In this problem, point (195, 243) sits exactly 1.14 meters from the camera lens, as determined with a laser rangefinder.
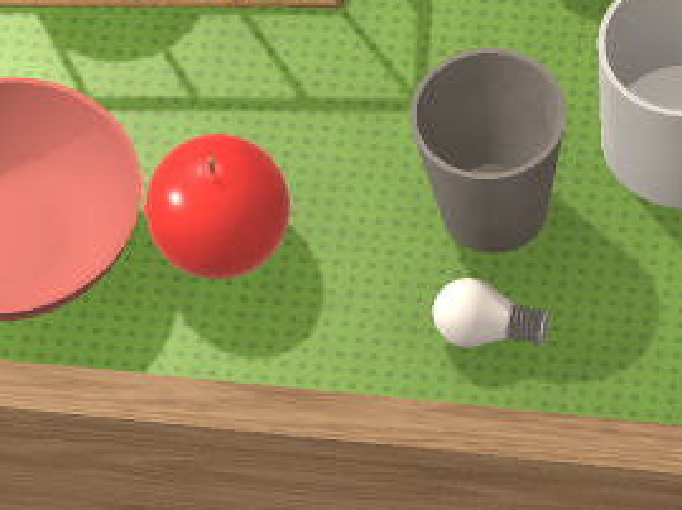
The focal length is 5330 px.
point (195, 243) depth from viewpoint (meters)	1.14
